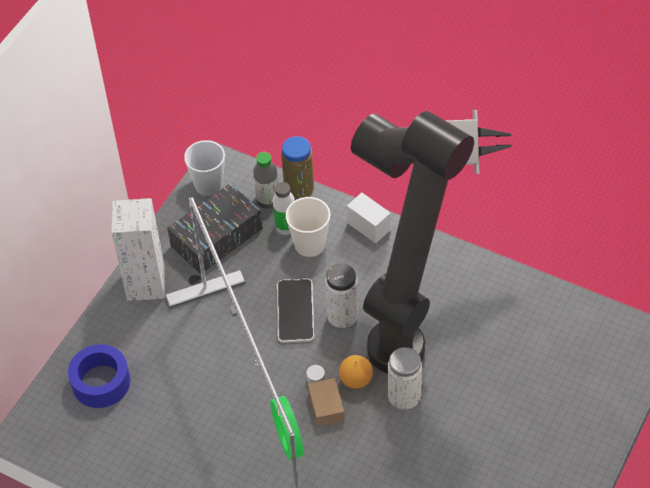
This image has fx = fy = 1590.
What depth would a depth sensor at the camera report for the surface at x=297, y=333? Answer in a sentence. It's roughly 10.2 ft from the lens.
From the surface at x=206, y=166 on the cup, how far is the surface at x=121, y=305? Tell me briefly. approx 1.2 ft
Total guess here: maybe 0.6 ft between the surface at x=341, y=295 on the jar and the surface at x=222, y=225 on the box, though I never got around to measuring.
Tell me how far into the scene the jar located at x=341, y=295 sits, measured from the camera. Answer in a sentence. The jar located at x=341, y=295 sits about 9.9 ft away.
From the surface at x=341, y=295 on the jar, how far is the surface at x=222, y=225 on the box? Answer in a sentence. I get 1.1 ft.
